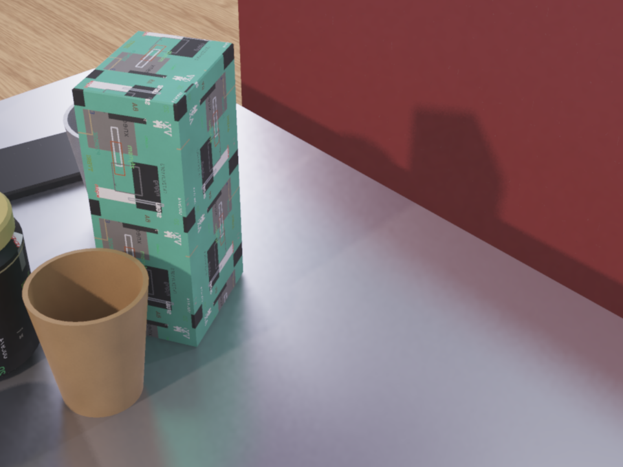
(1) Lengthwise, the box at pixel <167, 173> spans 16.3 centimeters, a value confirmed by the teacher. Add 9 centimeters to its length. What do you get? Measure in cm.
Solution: 25.3 centimeters
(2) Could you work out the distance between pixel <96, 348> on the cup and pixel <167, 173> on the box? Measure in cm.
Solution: 8.9 centimeters
